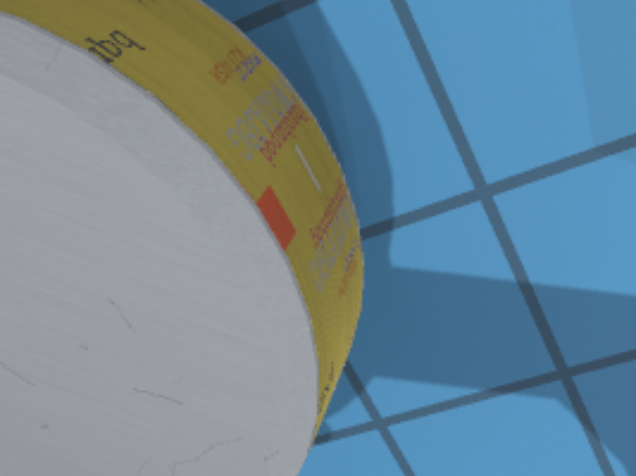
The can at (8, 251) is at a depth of 4.6 inches.
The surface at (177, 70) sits 4.5 inches from the camera.
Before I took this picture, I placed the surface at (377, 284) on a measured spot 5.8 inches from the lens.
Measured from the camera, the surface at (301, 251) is 4.6 inches away.
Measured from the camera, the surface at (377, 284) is 5.8 inches away.
